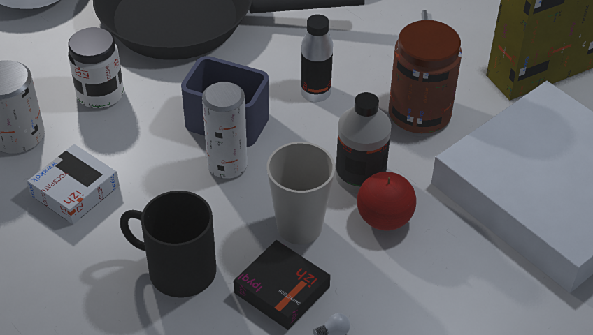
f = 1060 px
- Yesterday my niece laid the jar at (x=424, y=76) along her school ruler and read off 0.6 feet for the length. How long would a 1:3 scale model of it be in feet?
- 0.2 feet
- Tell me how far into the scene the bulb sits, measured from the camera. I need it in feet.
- 4.8 feet
